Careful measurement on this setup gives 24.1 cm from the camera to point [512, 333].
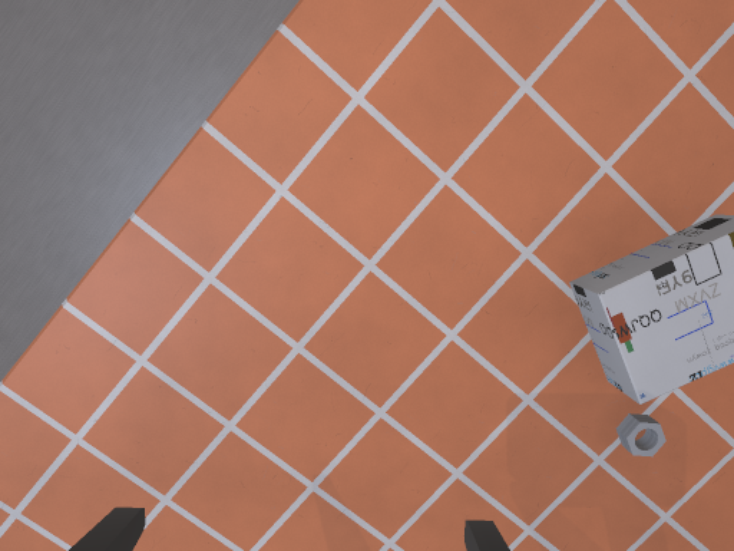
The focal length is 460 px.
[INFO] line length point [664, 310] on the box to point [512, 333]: 6.9 cm
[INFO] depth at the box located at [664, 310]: 21.1 cm
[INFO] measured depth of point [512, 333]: 24.1 cm
